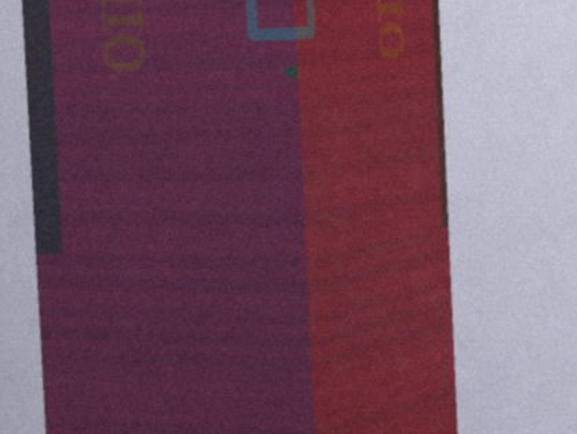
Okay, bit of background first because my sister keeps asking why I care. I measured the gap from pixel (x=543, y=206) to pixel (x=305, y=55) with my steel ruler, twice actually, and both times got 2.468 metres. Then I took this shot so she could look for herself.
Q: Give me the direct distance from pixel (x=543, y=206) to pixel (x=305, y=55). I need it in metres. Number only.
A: 2.468
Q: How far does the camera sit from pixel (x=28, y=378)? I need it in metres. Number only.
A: 3.123
